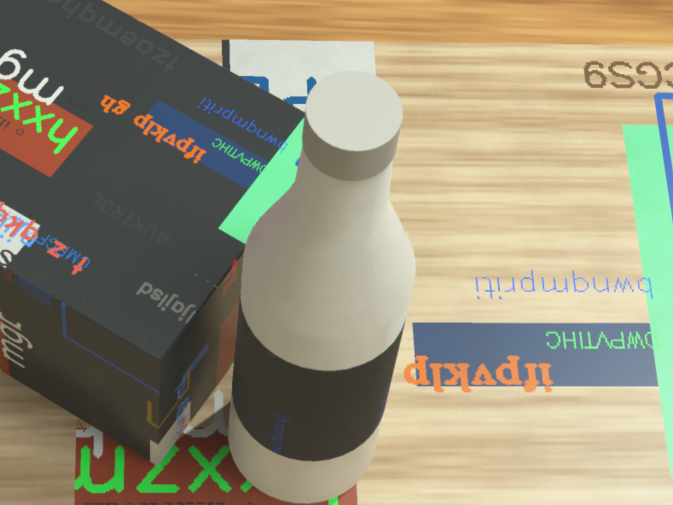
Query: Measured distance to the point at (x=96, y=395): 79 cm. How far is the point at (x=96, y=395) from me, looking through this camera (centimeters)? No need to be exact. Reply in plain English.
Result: The camera is separated from the point at (x=96, y=395) by 79 cm.
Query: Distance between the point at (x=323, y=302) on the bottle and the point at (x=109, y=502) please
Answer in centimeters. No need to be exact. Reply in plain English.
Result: The vector from the point at (x=323, y=302) on the bottle to the point at (x=109, y=502) has a length of 17 cm.
